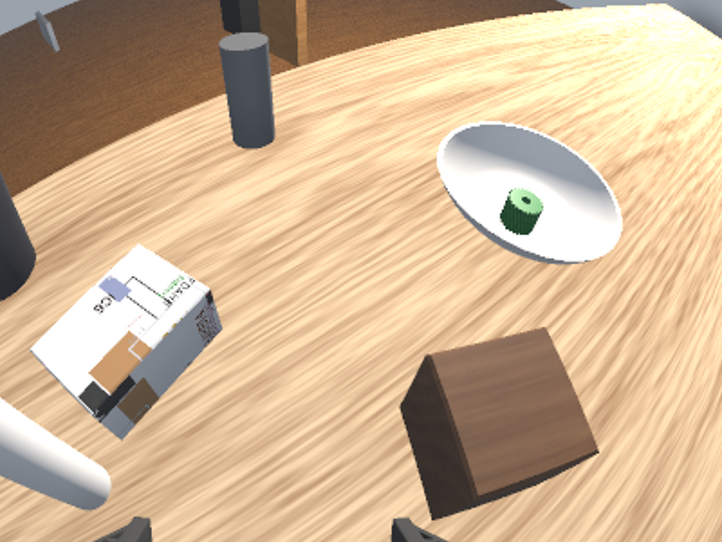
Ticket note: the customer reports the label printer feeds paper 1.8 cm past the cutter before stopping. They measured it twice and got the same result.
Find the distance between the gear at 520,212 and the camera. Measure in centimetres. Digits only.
24.8
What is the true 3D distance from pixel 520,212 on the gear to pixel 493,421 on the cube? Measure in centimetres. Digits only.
14.6
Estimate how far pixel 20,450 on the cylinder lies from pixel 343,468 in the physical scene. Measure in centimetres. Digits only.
12.3
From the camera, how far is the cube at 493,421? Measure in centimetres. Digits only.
13.7
